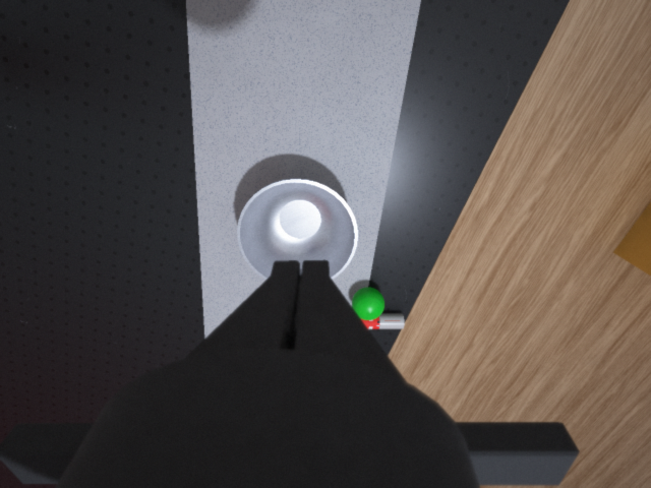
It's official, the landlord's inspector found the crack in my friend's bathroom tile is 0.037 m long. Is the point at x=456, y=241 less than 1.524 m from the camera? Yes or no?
Yes
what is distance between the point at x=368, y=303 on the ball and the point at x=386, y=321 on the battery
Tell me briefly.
I'd say 0.056 m.
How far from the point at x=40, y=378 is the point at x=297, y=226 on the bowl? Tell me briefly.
I'd say 0.474 m.
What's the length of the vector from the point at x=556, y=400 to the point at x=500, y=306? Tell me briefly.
roughly 0.603 m
